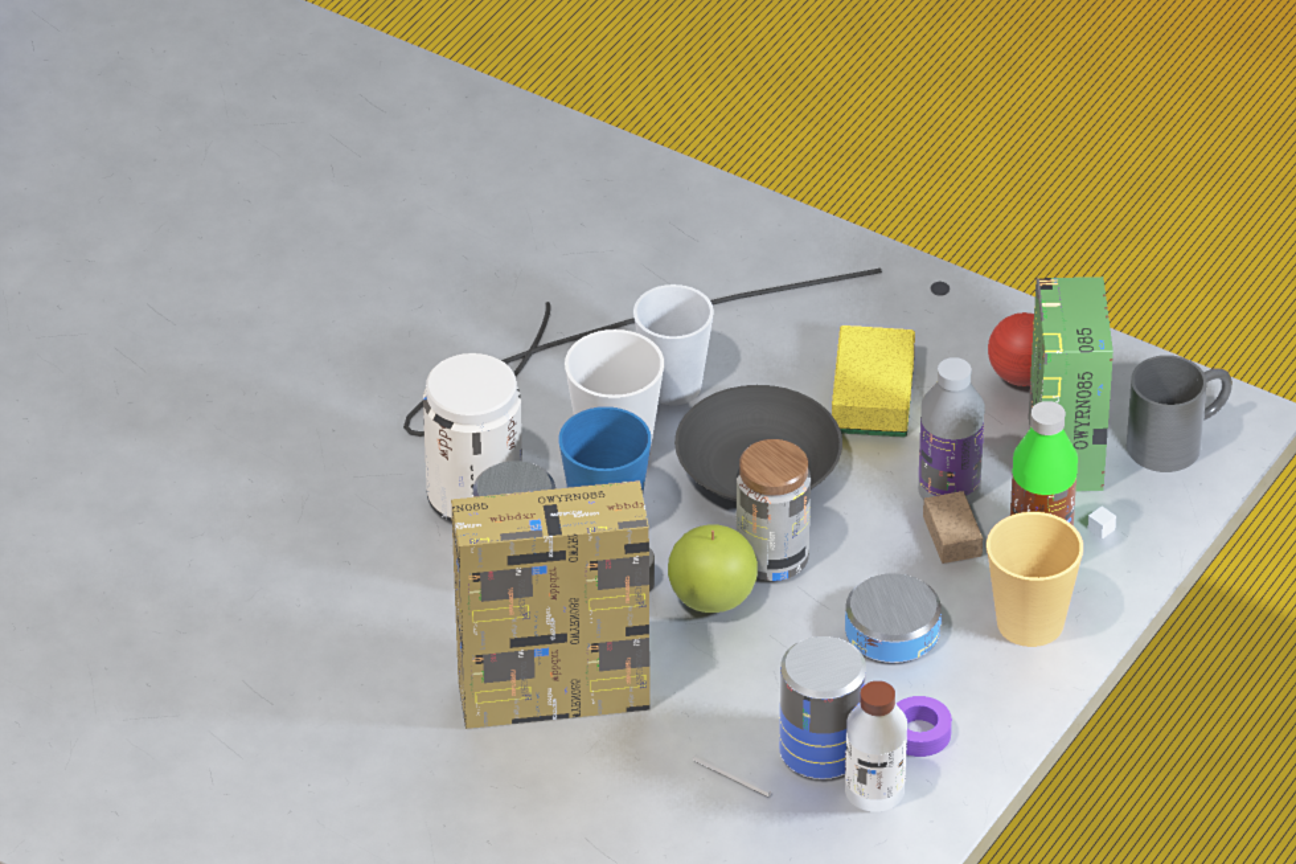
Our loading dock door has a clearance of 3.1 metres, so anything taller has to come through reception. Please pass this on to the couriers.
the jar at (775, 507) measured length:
0.13 metres
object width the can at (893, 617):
0.08 metres
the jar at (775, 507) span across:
0.06 metres
